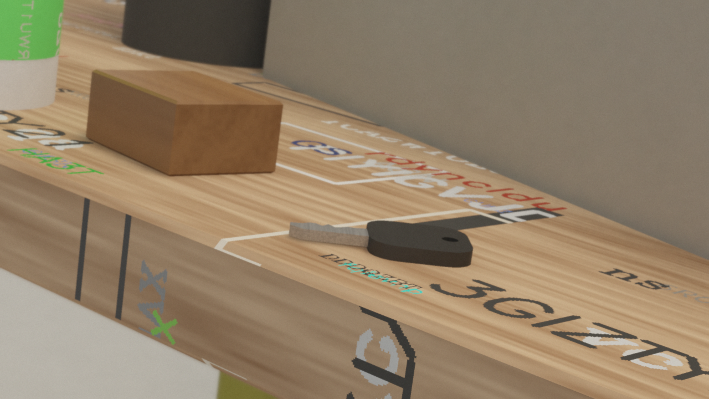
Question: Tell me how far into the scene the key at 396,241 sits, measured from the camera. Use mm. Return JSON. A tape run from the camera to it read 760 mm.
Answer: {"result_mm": 760}

